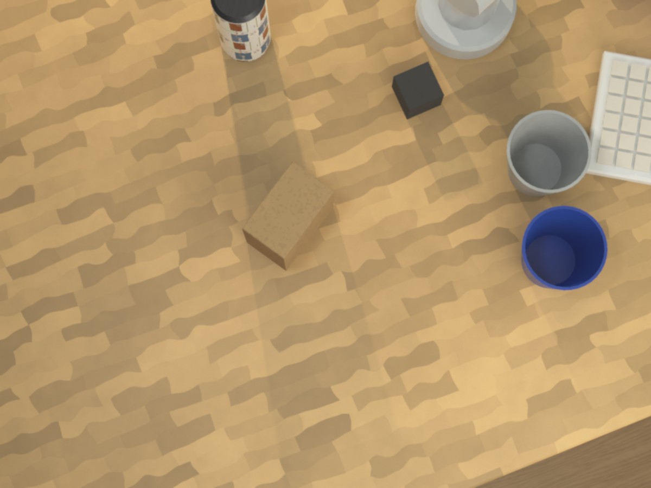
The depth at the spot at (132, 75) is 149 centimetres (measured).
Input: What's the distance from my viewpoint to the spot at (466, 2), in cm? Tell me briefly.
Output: 132 centimetres from the camera.
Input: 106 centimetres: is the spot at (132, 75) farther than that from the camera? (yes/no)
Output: Yes.
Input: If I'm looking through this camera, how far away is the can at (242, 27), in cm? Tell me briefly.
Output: The camera is 137 centimetres from the can at (242, 27).
